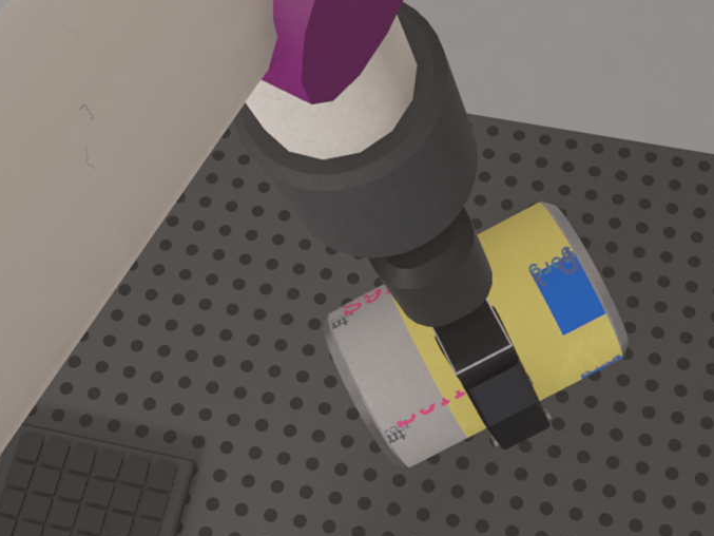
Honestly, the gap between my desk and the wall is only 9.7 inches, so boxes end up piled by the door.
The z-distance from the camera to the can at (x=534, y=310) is 18.8 inches.
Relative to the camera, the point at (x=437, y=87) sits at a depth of 12 inches.
